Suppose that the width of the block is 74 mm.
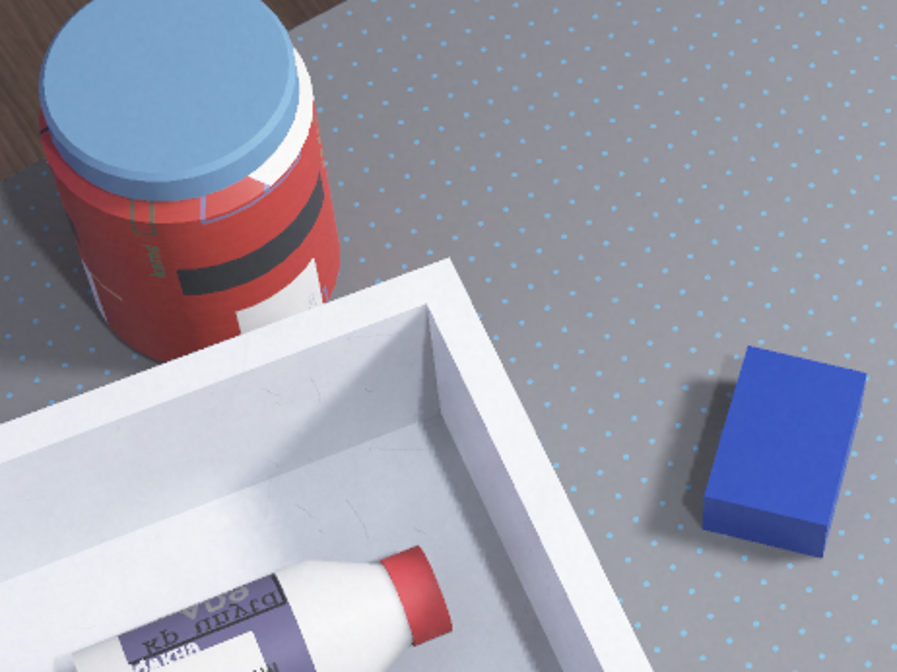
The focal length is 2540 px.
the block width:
74 mm
